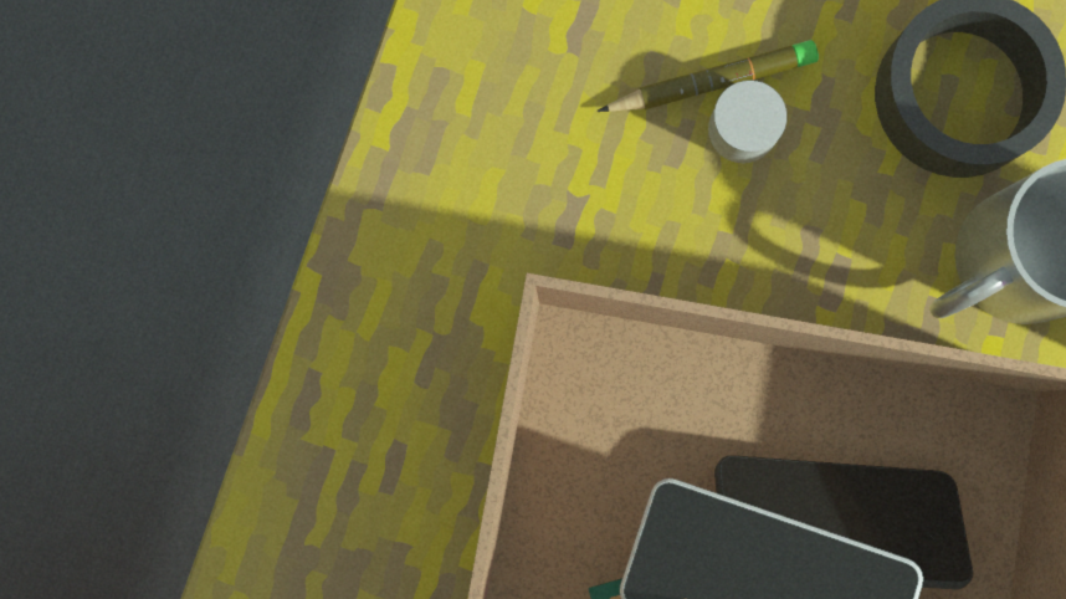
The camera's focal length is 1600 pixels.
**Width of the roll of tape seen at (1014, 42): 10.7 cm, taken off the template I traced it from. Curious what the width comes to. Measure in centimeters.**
10.7cm

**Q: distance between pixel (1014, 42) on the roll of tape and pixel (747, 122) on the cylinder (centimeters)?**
16.6cm

